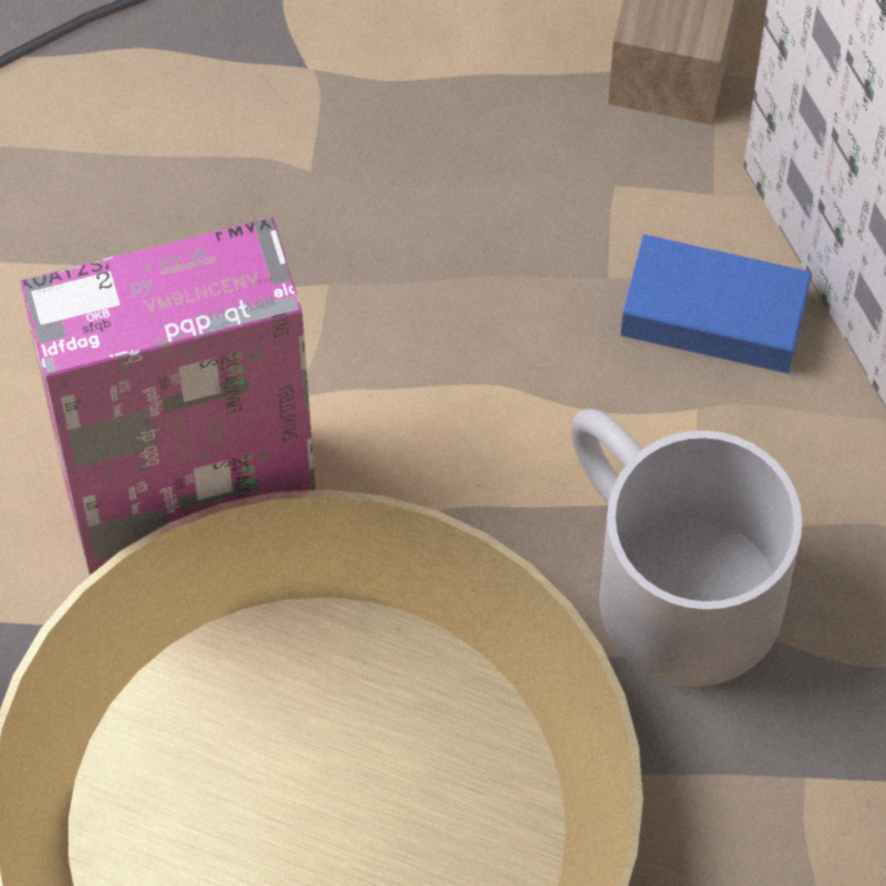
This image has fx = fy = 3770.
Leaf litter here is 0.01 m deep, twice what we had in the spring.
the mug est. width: 0.07 m
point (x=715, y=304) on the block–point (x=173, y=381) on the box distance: 0.26 m
